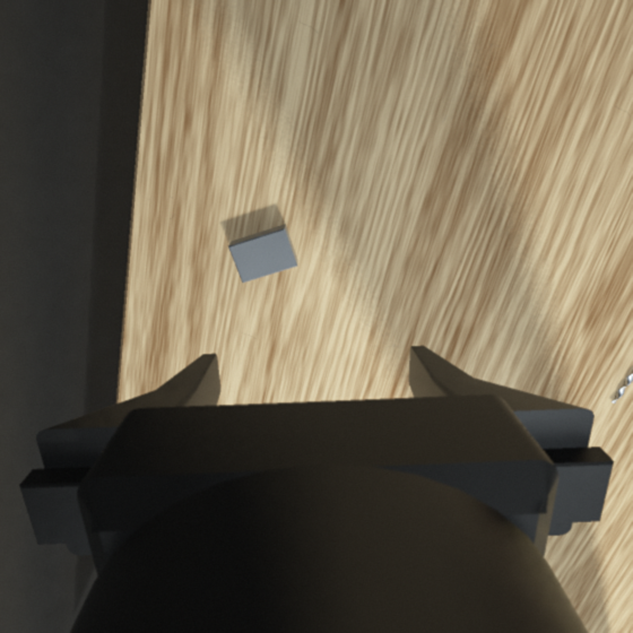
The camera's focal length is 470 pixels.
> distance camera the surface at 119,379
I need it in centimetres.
30.6
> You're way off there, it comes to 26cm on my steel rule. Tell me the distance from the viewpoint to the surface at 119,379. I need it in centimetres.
26
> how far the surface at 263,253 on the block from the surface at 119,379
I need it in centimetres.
11.4
